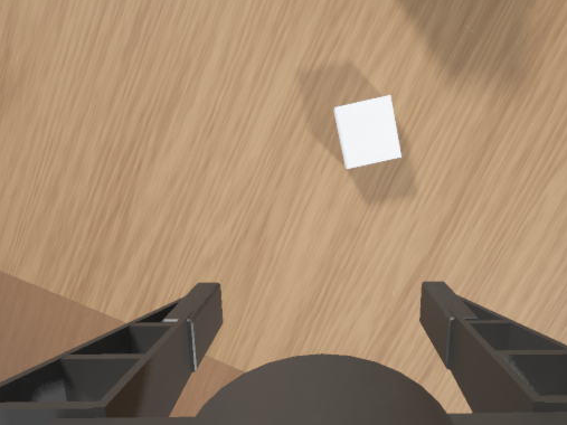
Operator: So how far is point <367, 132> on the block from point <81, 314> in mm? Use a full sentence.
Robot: Taking depth into account, point <367, 132> on the block and point <81, 314> are 1235 mm apart.
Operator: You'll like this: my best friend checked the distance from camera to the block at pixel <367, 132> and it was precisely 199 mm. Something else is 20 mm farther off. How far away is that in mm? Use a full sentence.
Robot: That would be 219 mm.
